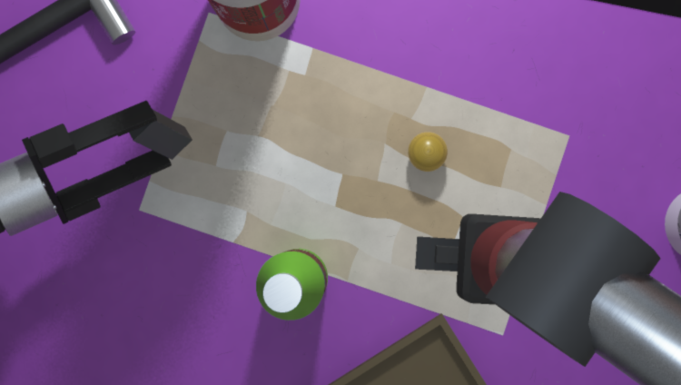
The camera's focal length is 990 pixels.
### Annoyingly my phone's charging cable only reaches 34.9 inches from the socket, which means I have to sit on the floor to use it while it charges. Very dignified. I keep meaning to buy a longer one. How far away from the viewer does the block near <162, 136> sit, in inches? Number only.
36

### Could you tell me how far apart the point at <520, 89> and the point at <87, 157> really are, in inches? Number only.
17.7

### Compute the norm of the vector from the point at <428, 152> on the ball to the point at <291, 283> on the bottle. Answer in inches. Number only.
10.1

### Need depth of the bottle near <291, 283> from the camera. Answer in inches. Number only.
30.5

